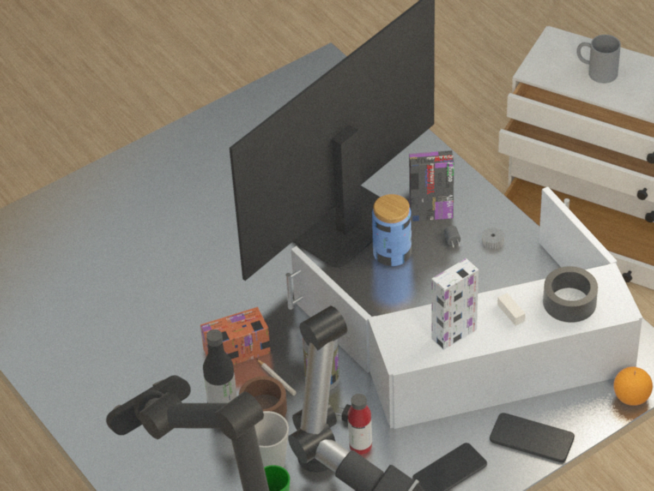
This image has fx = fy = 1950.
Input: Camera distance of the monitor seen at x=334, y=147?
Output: approximately 4.03 m
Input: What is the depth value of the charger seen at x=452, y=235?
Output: approximately 4.17 m
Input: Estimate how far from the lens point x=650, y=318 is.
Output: approximately 4.86 m
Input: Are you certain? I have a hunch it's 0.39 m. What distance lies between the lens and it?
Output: approximately 4.86 m
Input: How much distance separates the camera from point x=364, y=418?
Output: approximately 3.74 m
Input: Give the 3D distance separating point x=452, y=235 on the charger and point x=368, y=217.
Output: approximately 0.2 m
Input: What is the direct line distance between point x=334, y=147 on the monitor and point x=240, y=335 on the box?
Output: approximately 0.44 m
